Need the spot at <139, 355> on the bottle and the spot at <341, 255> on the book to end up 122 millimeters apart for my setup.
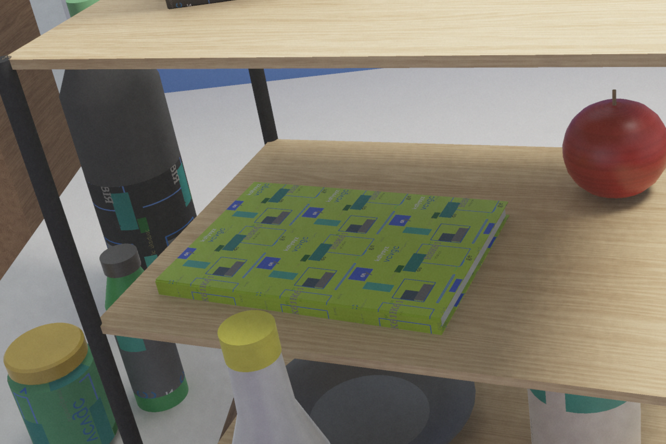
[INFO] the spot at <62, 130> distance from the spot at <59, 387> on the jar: 1701 millimeters
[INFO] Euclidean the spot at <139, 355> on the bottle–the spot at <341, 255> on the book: 254 millimeters
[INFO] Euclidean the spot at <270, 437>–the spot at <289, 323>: 87 millimeters
